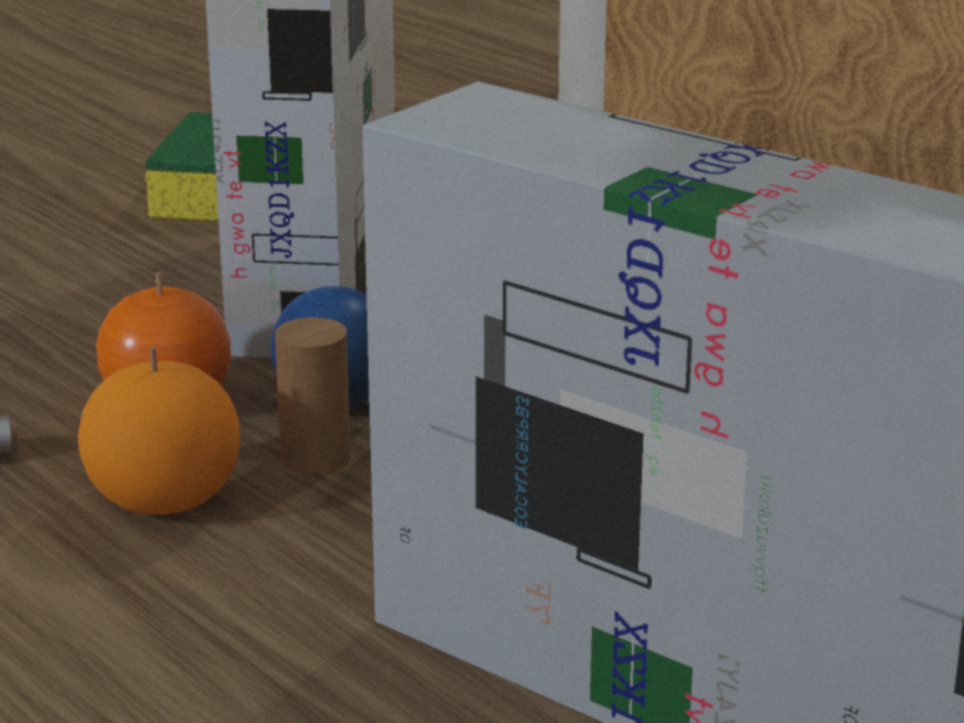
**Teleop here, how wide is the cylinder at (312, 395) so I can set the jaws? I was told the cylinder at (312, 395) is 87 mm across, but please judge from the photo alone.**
30 mm wide.

